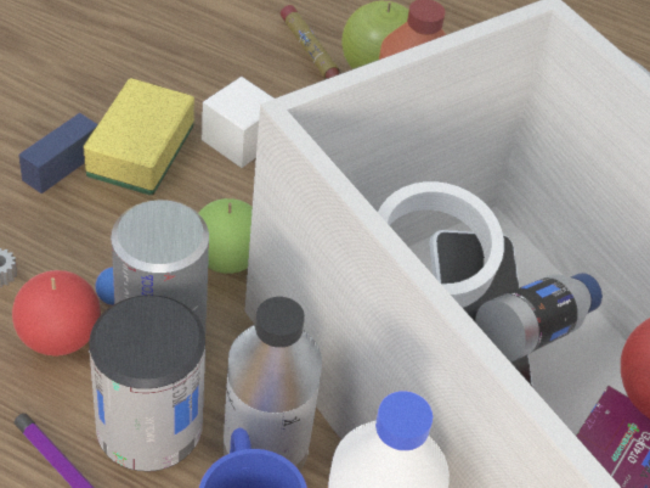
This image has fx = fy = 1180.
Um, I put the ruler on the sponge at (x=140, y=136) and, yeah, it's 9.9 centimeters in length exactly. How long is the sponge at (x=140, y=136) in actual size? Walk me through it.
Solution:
Actual span = 9.9 cm (as stated)
There's nothing to calculate: the length is 9.9 cm.
